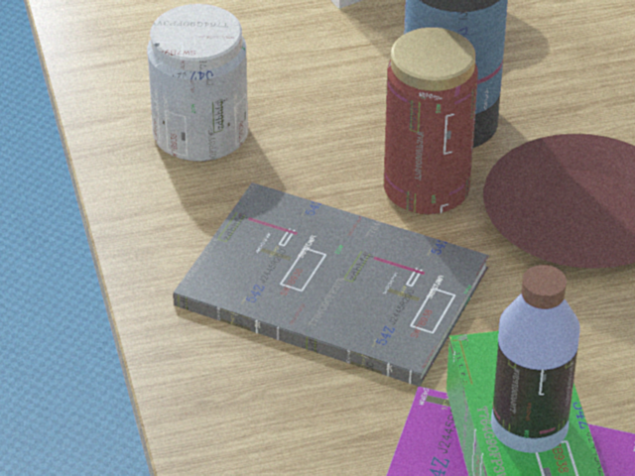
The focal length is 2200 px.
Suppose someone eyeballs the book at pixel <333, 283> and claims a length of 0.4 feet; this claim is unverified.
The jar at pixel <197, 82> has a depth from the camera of 6.2 feet.
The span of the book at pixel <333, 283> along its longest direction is 0.7 feet.
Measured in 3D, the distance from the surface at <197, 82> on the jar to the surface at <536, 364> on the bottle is 1.6 feet.
